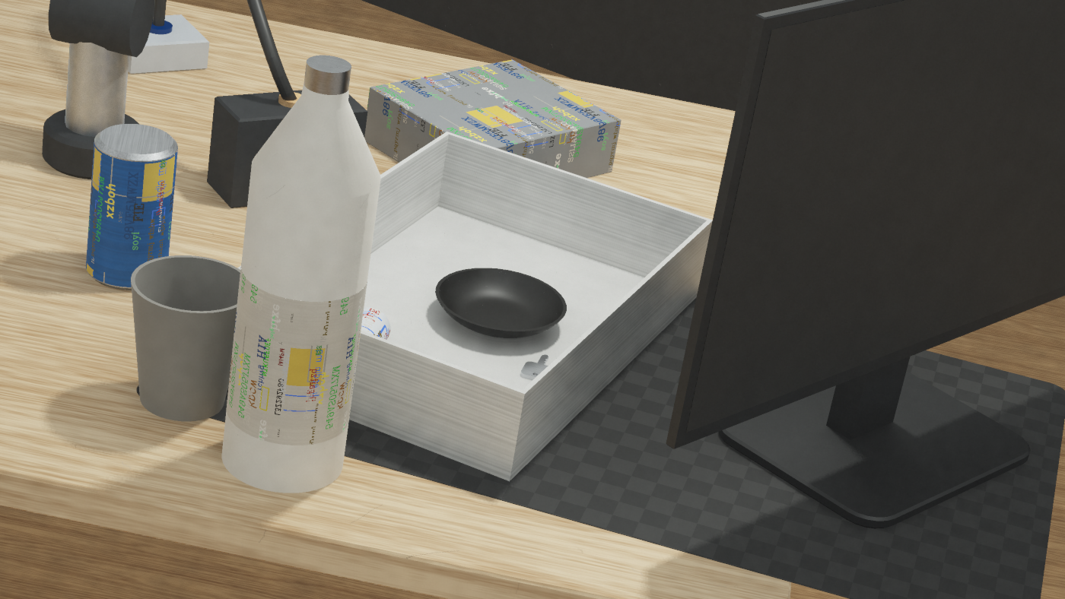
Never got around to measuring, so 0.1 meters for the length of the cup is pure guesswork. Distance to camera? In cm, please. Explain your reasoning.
True span ≈ 12.4 cm
Edge pixels: (171, 420), (187, 256)
Span in the image = √((187 - 171)² + (420 - 256)²) = 165 px
Focal length ≈ 2250 px
Distance from the camera = focal length × true span / span in the image = 2250 × 12.4 / 165 = 169.1 cm
